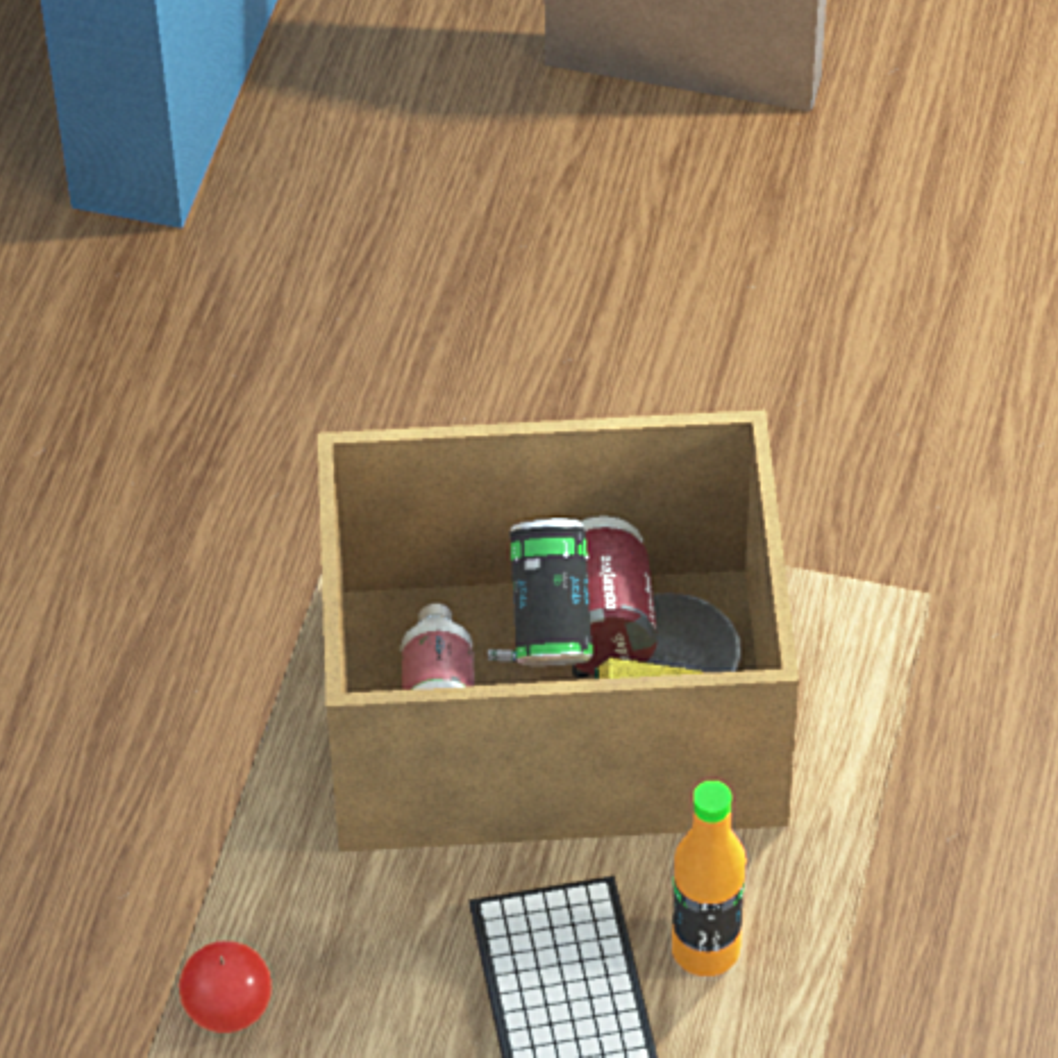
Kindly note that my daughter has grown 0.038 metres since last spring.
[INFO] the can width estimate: 0.06 metres
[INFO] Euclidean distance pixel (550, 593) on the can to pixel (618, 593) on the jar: 0.09 metres
